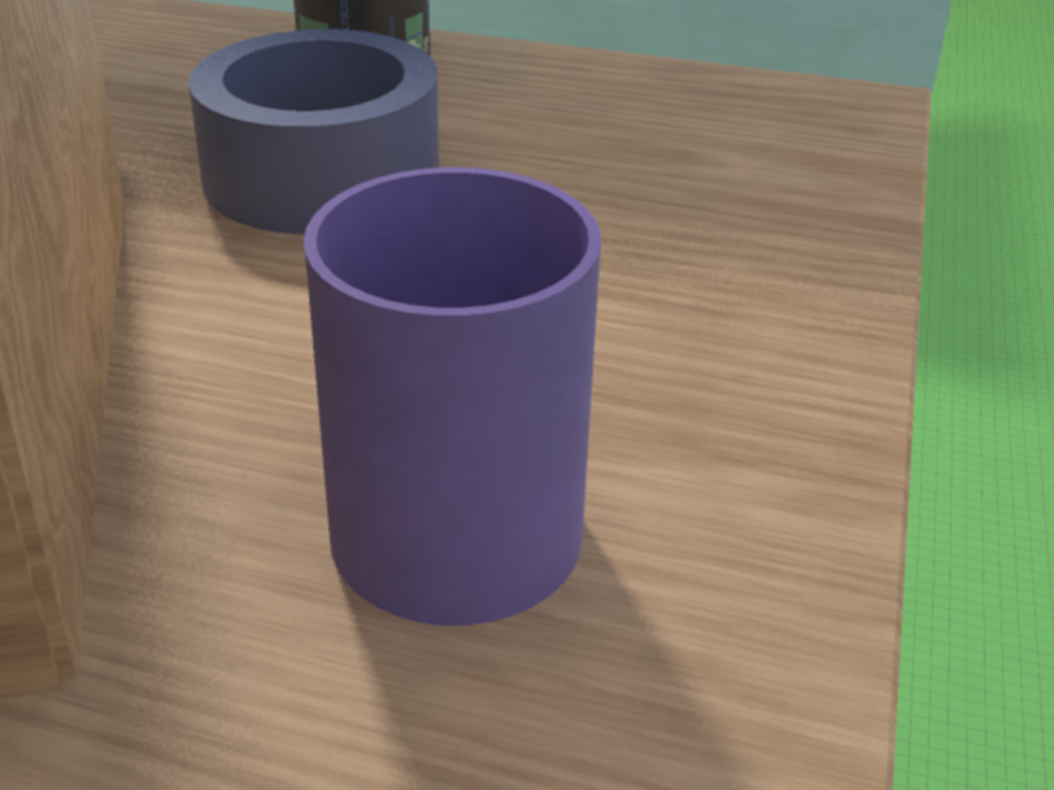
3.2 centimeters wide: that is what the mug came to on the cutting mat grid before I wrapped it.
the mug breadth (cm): 3.2
